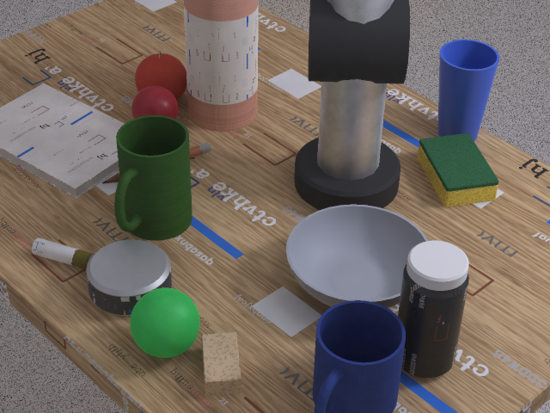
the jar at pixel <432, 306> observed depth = 0.971 m
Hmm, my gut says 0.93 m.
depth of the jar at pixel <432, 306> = 0.971 m
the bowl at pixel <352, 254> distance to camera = 1.168 m
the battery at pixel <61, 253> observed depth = 1.145 m
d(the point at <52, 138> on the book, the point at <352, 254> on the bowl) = 0.399 m
